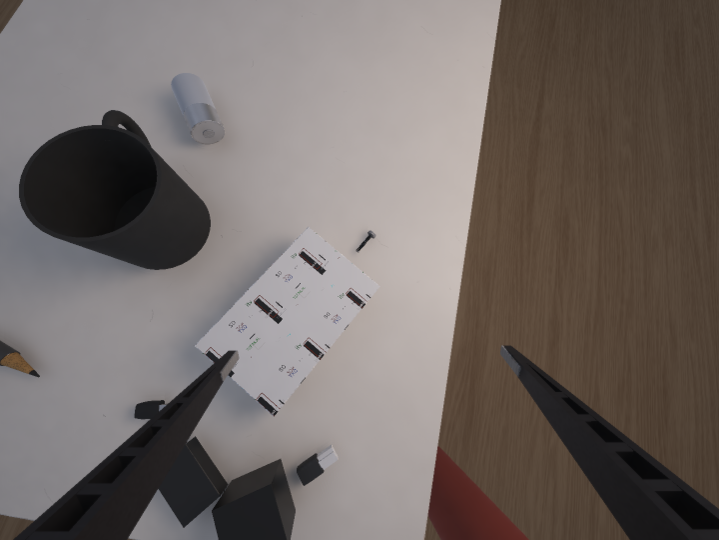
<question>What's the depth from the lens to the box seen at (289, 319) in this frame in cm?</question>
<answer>Depth: 23.7 centimeters.</answer>
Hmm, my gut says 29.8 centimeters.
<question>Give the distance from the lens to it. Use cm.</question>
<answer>I'd estimate 23.7 centimeters.</answer>
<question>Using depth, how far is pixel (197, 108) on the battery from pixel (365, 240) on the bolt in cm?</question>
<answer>The distance is about 21.3 centimeters.</answer>
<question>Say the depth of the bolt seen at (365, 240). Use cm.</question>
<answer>Approximately 29.6 centimeters.</answer>
